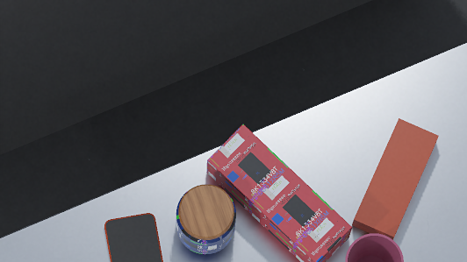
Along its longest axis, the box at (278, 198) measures 0.2 m.
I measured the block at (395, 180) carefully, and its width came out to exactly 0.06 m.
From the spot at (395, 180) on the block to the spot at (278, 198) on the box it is 0.17 m.
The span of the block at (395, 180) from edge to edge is 0.06 m.
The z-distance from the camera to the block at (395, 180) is 4.15 m.
